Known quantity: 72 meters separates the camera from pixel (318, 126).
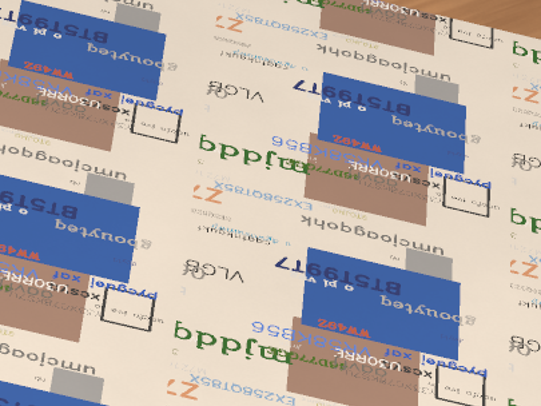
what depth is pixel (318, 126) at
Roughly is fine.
That 72 meters doesn't fit this picture. I'd estimate 1.16 meters.
